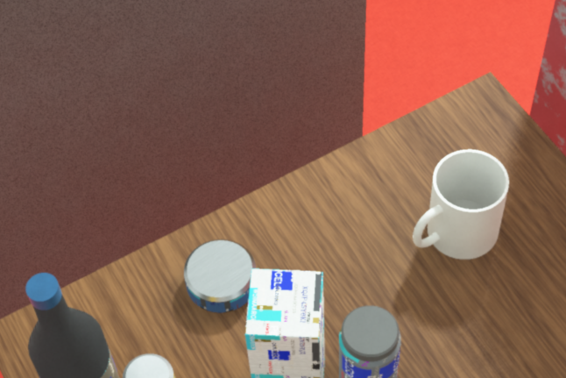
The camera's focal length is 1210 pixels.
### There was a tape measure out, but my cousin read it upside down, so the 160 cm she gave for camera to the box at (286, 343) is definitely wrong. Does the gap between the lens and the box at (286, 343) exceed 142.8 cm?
No

